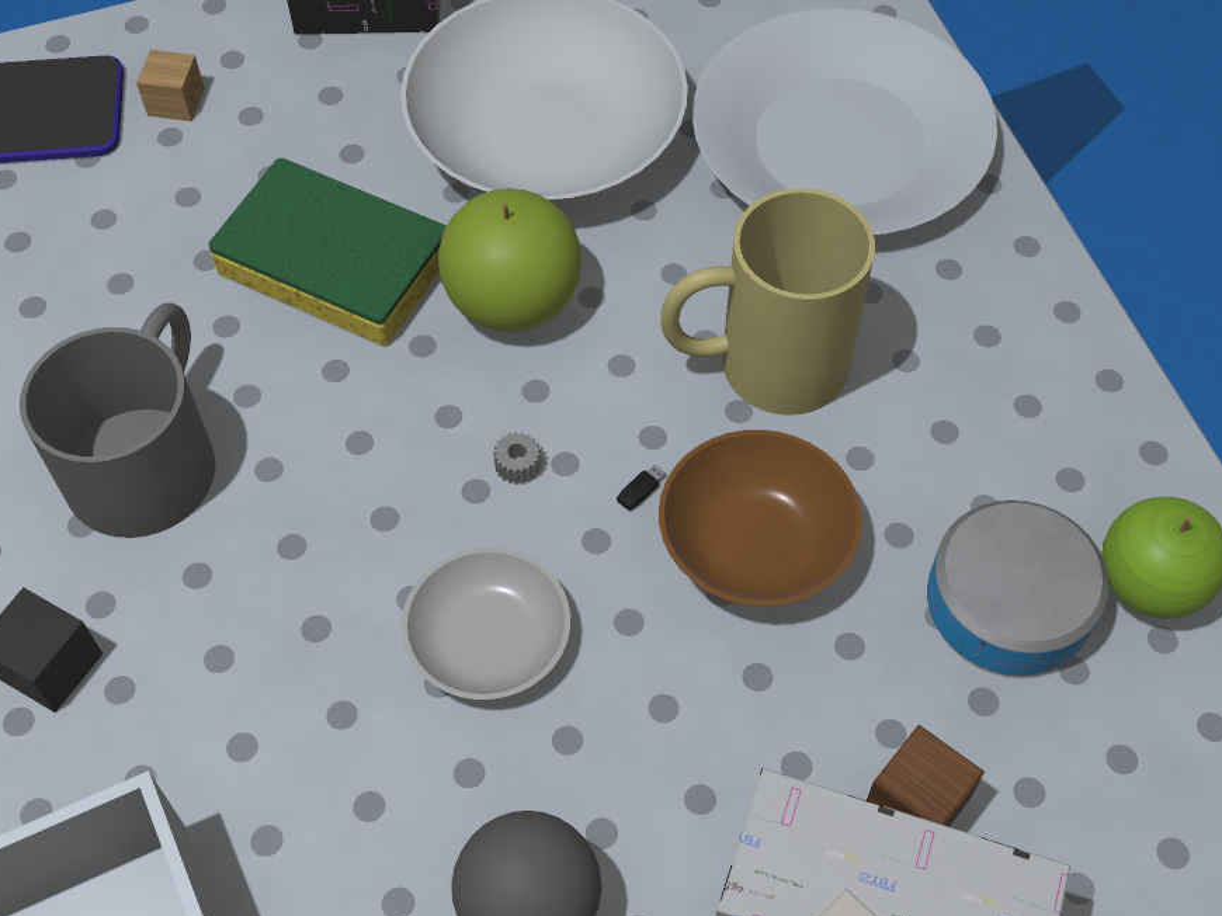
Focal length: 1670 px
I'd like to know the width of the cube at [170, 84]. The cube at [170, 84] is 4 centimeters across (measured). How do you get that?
Physical span = 4.0 cm, as given
No estimate is needed, so the answer is 4.0 cm.
